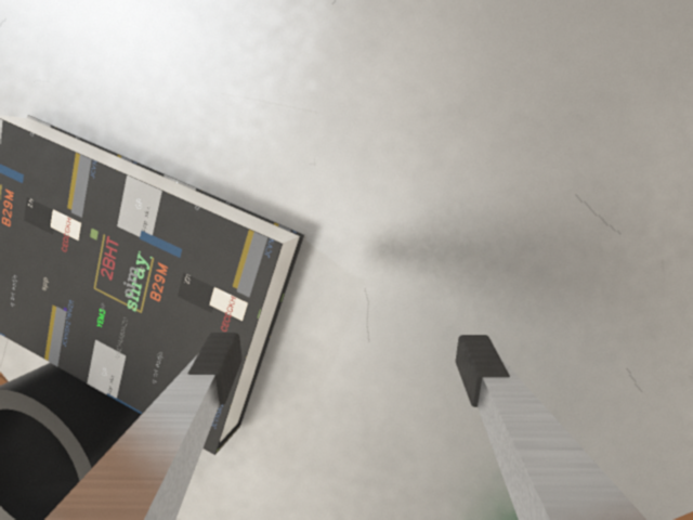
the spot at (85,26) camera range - 21.8 cm
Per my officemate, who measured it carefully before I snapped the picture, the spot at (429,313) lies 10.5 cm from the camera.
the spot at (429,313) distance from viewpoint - 10.5 cm
